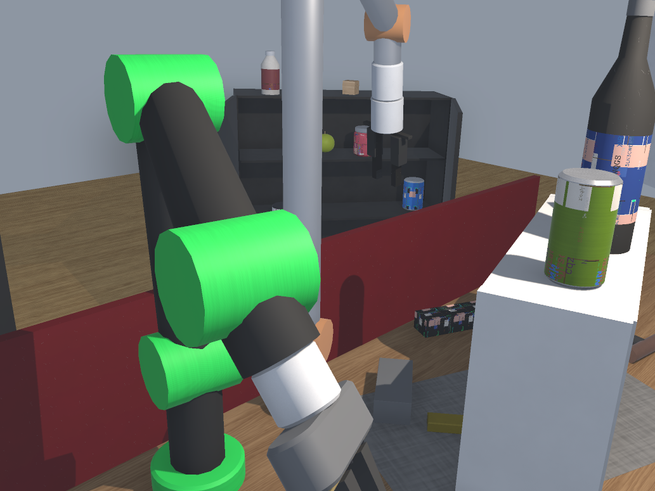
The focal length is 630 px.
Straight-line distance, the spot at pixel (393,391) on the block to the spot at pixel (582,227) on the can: 40 cm.
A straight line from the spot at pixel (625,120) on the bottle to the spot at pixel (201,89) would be 48 cm long.
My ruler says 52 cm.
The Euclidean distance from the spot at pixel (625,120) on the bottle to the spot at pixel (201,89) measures 52 cm.
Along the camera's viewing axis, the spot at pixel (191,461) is 81 cm out.
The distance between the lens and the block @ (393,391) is 99 cm.
